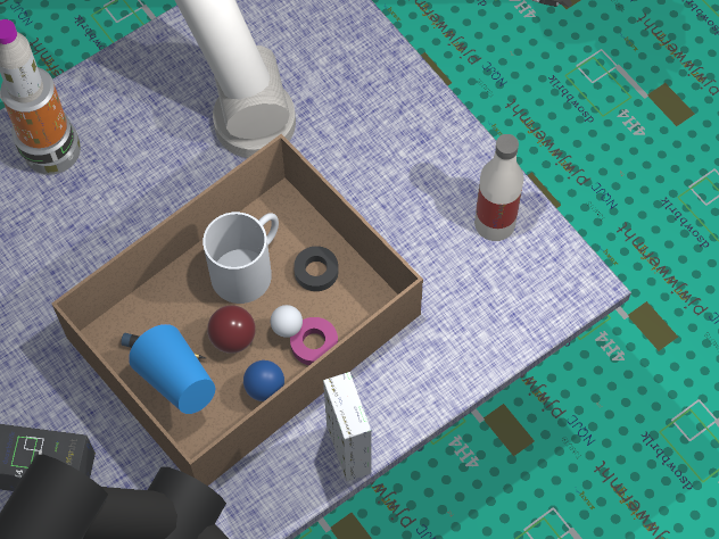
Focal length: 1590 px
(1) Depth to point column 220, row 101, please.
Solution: 2.3 m.
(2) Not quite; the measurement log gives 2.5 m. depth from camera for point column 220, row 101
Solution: 2.5 m.
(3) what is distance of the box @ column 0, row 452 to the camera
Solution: 2.27 m.
